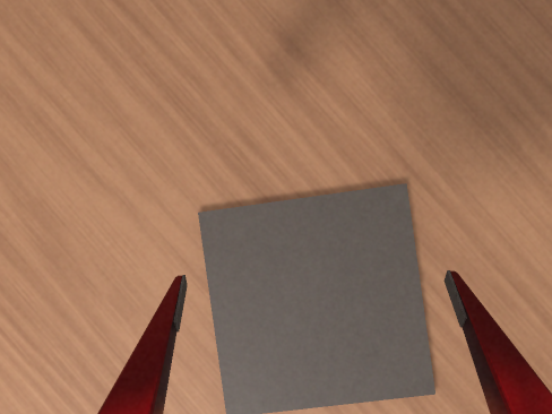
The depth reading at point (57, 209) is 0.211 m.
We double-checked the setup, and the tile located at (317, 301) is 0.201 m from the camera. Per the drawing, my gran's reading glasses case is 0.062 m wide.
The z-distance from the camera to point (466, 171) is 0.198 m.
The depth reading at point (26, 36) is 0.21 m.
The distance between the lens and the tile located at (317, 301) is 0.201 m.
